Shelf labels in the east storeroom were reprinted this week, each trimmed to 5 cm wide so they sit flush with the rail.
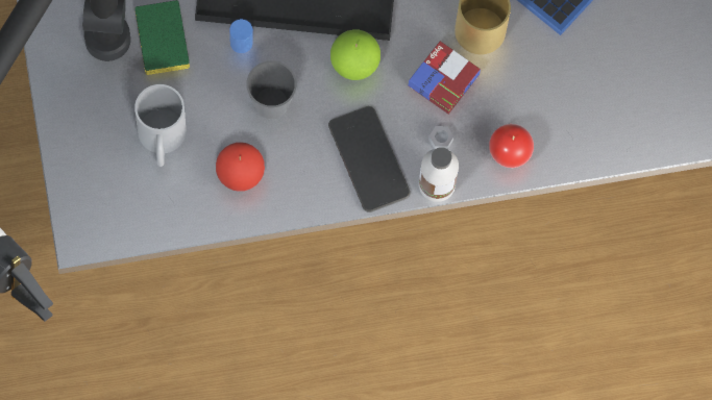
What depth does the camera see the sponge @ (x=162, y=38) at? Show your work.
Actual size ~ 11.0 cm
Endpoints: (156, 3), (167, 71)
Apparent size = sqrt((167 - 156)**2 + (71 - 3)**2) = 69 px
Focal length ~ 2900 px
Depth = focal length * actual size / apparent size = 2900 * 11.0 / 69 = 462.3 cm
